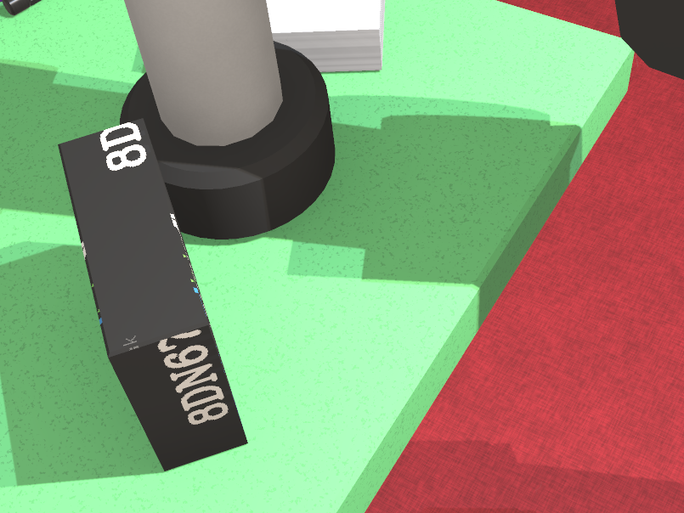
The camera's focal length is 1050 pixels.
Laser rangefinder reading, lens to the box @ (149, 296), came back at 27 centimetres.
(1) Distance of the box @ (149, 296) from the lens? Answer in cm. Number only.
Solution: 27
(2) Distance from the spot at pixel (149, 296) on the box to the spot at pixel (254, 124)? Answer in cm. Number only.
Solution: 9.4
